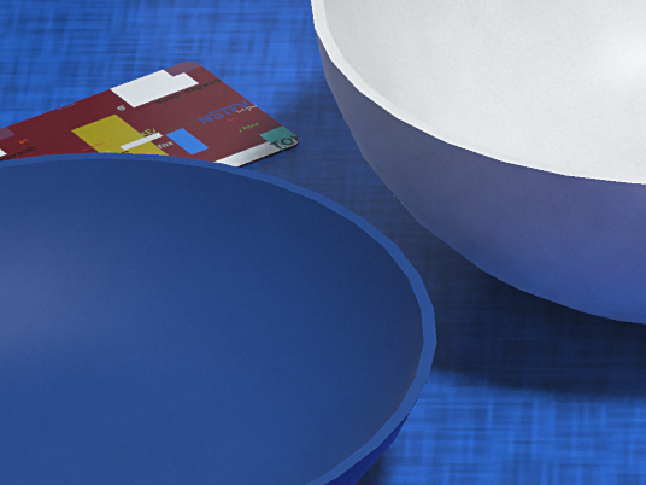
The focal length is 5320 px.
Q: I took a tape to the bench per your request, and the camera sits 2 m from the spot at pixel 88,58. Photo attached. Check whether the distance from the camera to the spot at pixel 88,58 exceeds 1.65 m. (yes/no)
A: yes
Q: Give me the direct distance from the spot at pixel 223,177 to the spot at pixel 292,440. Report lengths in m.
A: 0.11
